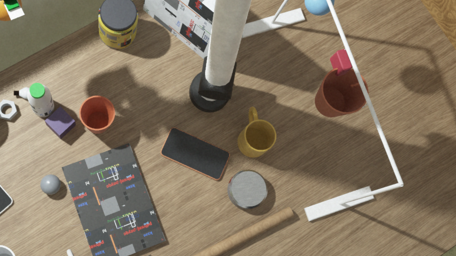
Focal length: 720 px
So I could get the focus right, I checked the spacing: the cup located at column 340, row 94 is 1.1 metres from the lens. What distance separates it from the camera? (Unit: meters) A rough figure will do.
1.1 metres
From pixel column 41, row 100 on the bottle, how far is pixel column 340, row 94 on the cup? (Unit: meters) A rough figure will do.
0.5 metres
